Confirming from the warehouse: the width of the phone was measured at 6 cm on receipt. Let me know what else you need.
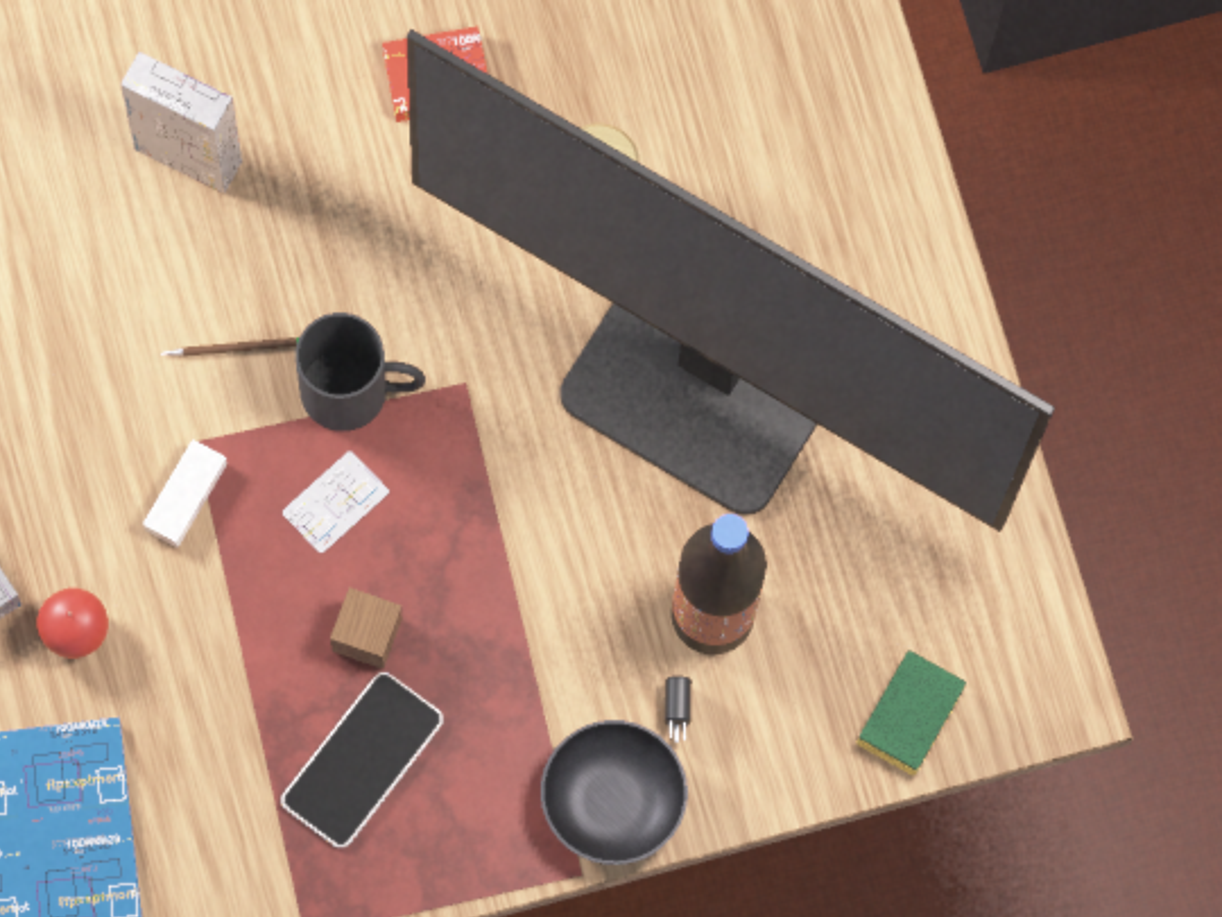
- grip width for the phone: 6 cm
